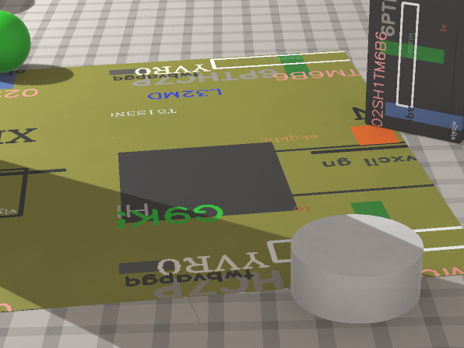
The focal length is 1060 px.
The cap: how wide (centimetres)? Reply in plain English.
5.2 centimetres wide.
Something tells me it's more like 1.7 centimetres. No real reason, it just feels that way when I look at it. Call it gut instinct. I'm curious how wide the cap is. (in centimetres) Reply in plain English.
5.2 centimetres
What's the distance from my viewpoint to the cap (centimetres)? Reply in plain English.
Estimated at 41.7 centimetres.
